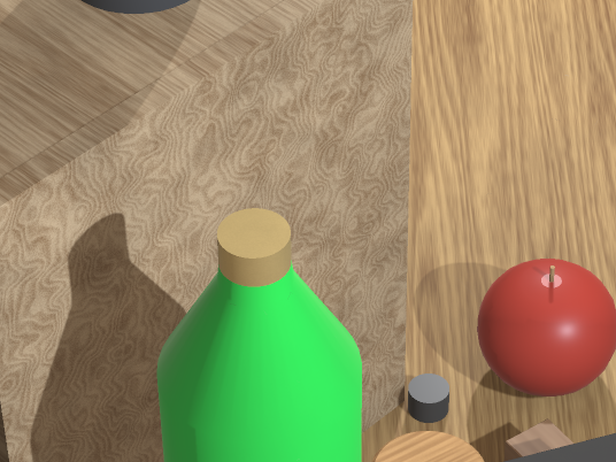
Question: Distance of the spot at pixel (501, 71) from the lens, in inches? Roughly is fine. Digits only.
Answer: 60

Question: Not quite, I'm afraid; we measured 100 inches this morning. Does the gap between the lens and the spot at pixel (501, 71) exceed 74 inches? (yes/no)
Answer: yes

